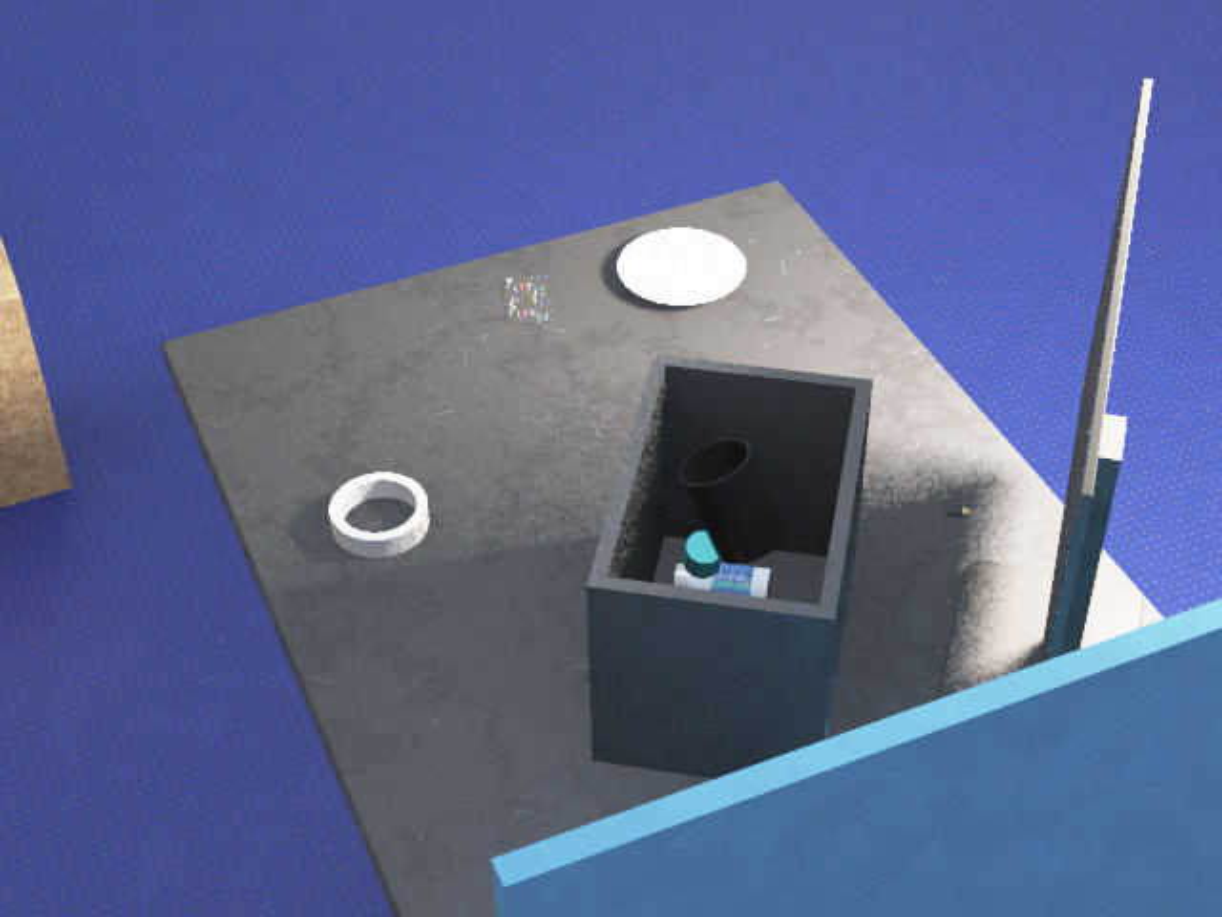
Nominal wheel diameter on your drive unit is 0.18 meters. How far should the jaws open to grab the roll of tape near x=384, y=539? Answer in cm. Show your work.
Distance from the camera ≈ 191.6 cm
Edges: (331, 514), (428, 514)
Apparent size = 428 − 331 = 97 px
Focal length ≈ 1950 px
Real size = distance from the camera × apparent size / focal length = 191.6 × 97 / 1950 = 9.5 cm
